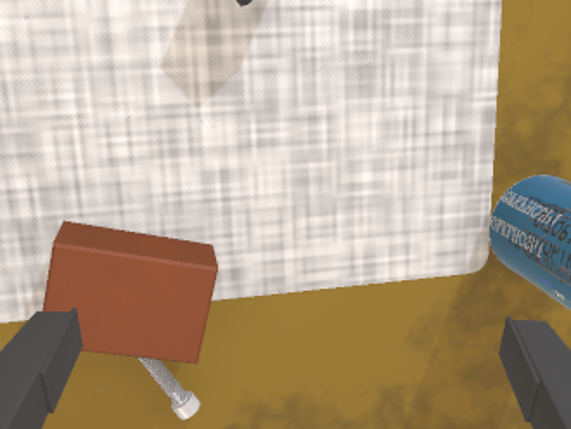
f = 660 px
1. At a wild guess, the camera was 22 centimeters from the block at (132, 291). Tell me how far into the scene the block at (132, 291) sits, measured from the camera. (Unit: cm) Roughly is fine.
The camera is 28 centimeters from the block at (132, 291).
